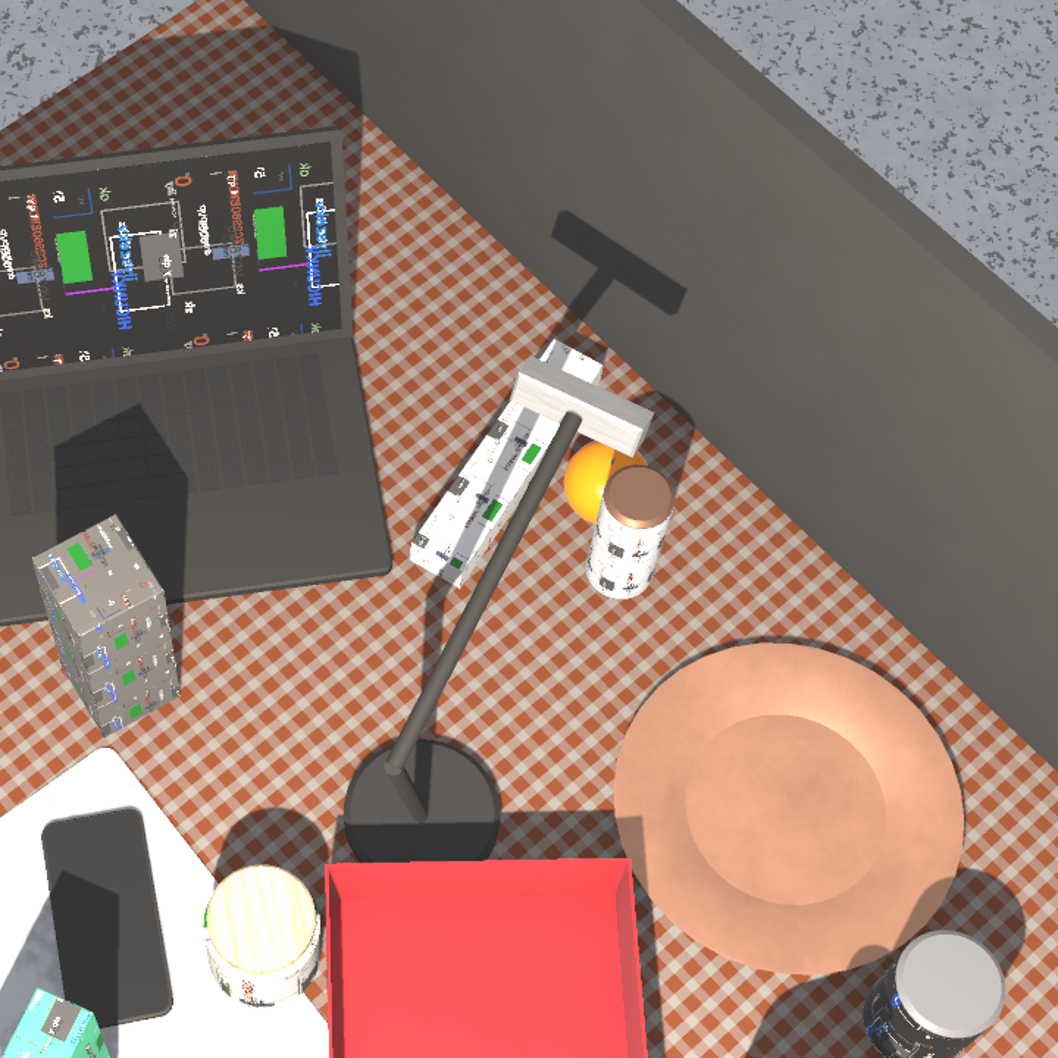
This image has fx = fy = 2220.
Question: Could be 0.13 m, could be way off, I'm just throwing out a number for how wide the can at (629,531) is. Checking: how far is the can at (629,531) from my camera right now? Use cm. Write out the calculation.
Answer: True size ≈ 5.2 cm
Endpoints: (595, 523), (663, 540)
Apparent size = √((663 − 595)² + (540 − 523)²) = 70 px
Depth = focal length × true size ÷ apparent size = 2220 × 5.2 ÷ 70 = 164.9 cm
